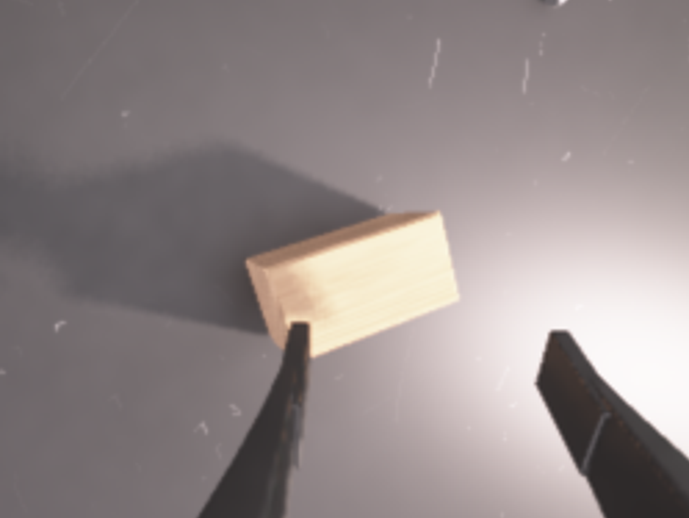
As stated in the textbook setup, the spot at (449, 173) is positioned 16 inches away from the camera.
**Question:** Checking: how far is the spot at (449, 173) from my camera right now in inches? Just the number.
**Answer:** 16

